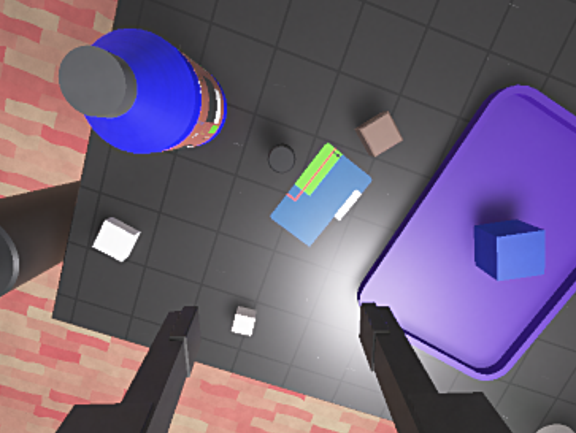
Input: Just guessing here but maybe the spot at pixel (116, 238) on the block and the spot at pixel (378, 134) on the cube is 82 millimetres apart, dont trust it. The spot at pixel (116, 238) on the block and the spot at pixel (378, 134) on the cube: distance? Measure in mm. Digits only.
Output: 248
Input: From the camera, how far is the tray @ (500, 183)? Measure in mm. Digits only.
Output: 335
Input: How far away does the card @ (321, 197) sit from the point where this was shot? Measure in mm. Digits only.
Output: 341
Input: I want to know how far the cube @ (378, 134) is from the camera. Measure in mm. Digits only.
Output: 303
